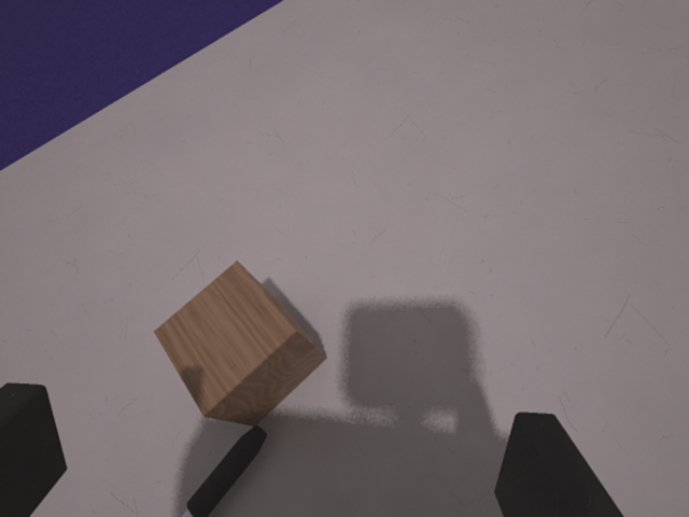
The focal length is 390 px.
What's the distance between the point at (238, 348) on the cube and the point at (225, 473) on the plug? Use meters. ~0.055 metres
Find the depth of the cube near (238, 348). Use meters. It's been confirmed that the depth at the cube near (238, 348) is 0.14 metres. 0.14 metres
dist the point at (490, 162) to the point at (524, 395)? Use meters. ~0.117 metres
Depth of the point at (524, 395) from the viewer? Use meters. ~0.15 metres
